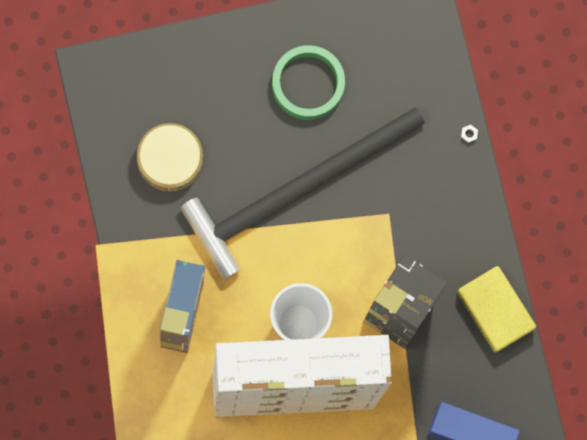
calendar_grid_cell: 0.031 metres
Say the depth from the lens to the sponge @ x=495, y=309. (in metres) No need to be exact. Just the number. 3.5
